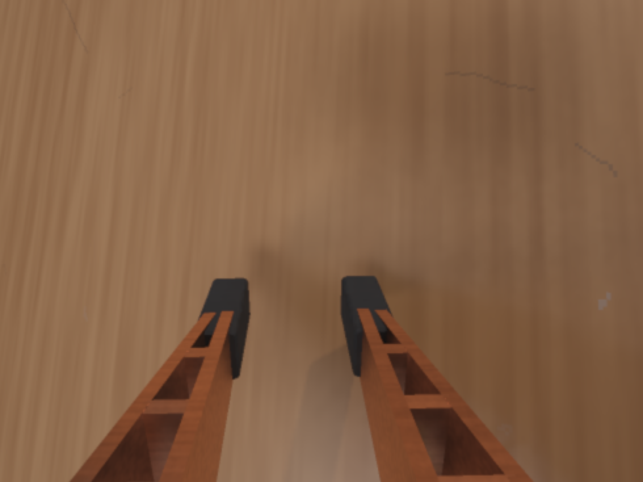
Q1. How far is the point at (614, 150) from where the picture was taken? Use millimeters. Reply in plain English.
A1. Around 93 mm.

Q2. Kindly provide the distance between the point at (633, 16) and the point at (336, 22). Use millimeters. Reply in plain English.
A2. Approximately 73 mm.

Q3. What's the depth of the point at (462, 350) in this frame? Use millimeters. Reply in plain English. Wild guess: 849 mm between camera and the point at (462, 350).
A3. Looks like 100 mm.

